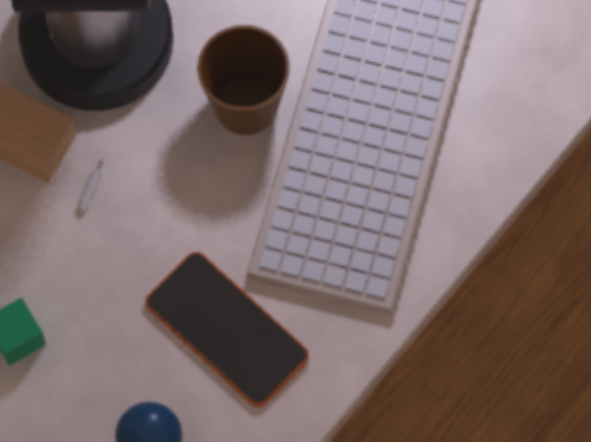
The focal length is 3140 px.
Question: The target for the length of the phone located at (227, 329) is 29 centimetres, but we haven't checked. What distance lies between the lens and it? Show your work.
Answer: True span: about 13.9 cm
Opposite edges: (169, 275), (285, 382)
Span in the image = sqrt((285 - 169)^2 + (382 - 275)^2) = 158 px
Depth = focal length * true span / span in the image = 3140 * 13.9 / 158 = 276.2 cm
